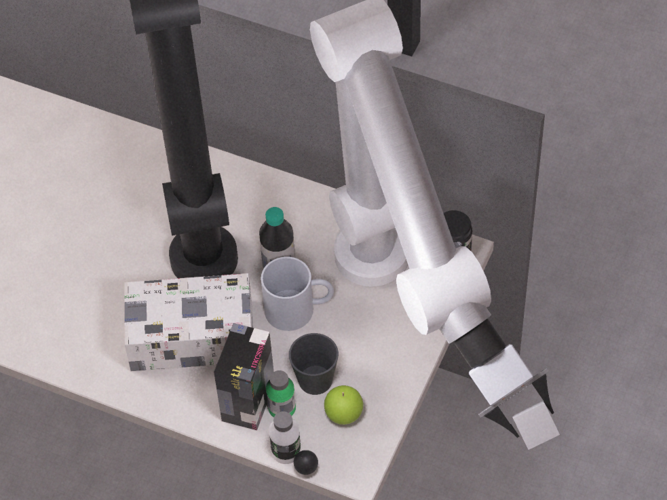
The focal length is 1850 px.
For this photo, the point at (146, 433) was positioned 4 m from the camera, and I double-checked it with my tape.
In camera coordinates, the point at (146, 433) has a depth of 4 m.
